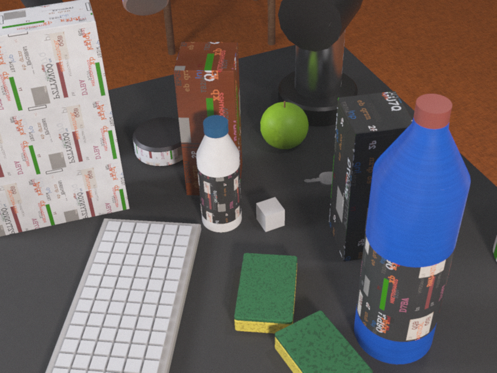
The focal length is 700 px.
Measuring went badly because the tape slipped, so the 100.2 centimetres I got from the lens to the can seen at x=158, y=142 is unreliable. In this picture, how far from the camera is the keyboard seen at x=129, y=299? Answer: 82 centimetres
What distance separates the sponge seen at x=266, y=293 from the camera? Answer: 81.1 centimetres
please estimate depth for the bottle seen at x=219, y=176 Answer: 86.3 centimetres
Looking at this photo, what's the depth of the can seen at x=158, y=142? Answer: 101.9 centimetres
